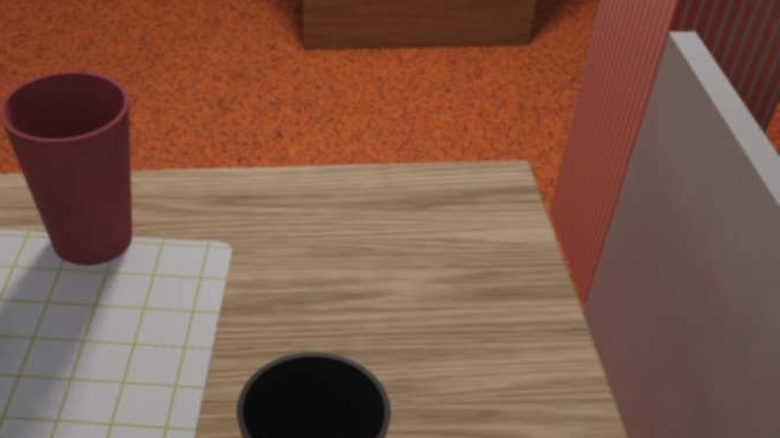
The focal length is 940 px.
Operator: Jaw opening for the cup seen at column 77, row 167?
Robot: 7.3 cm
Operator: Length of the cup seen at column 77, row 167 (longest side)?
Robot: 13.2 cm
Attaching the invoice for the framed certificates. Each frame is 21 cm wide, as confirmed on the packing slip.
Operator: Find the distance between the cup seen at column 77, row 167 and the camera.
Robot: 60.2 cm
